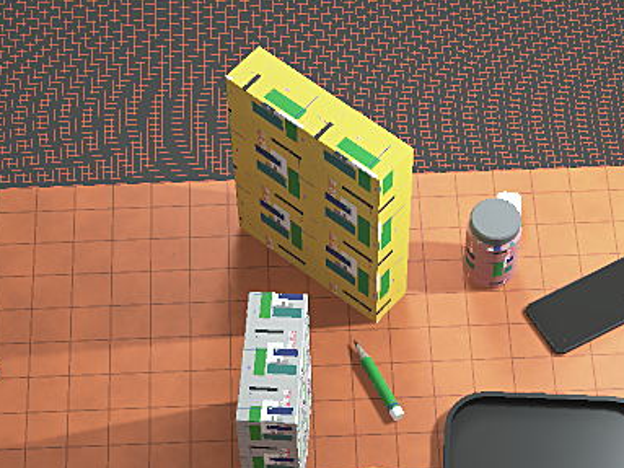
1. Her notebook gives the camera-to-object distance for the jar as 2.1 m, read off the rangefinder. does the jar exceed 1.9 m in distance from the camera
Yep.
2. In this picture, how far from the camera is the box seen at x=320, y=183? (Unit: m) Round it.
Around 2 m.
